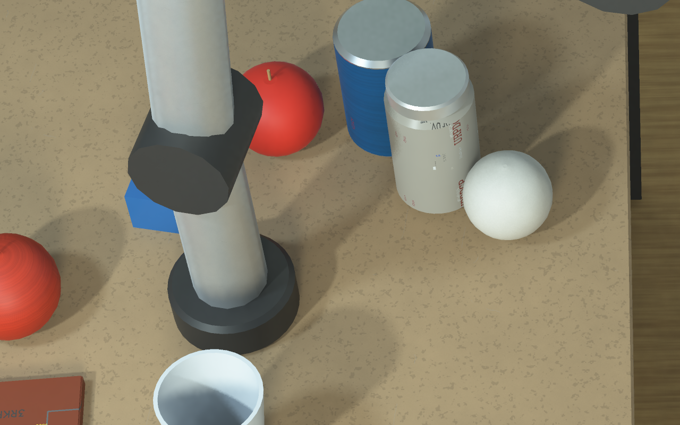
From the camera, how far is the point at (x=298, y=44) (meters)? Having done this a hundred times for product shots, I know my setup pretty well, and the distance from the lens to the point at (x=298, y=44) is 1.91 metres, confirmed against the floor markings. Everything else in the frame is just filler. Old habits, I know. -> 1.91 metres
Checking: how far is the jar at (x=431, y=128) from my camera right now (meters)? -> 1.7 metres
